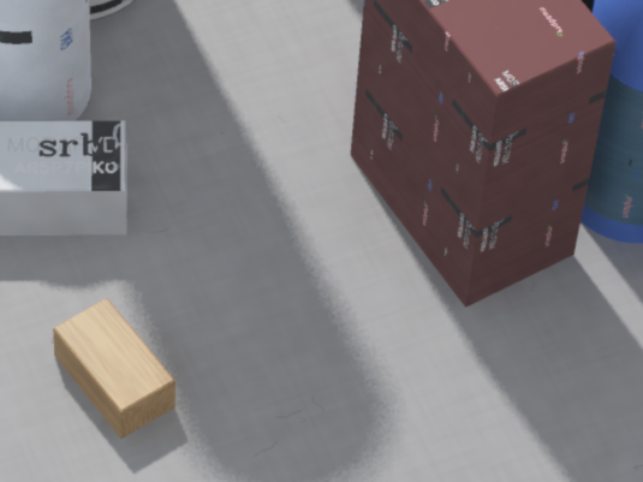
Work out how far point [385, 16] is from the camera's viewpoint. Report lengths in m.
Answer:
about 1.38 meters
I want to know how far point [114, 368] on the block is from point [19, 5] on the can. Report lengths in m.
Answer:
about 0.17 meters
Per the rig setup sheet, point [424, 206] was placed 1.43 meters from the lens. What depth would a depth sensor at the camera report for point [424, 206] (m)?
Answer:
1.43 meters
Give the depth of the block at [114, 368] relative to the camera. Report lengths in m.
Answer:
about 1.38 meters
